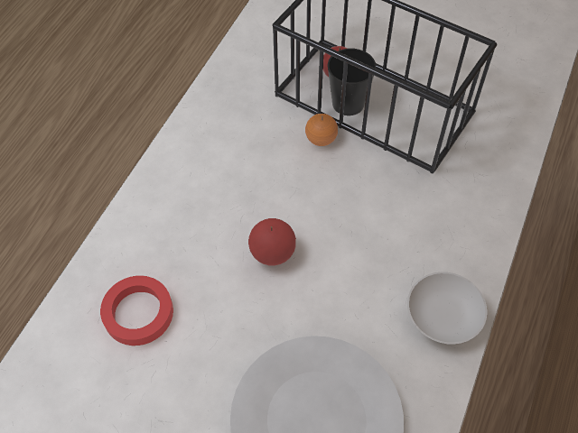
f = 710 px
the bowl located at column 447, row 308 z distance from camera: 114.7 centimeters
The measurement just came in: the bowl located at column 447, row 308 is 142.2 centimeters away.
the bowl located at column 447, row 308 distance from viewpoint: 142.2 centimeters
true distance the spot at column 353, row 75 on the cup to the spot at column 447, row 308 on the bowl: 60.9 centimeters
